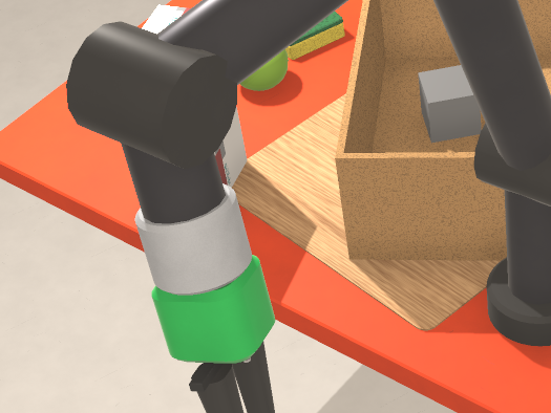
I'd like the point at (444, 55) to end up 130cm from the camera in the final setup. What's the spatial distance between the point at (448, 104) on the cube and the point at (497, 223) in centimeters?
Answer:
17
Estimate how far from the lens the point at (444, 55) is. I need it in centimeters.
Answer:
149.3
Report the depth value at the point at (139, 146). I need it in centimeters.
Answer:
79.8
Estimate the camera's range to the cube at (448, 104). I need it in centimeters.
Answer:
136.9
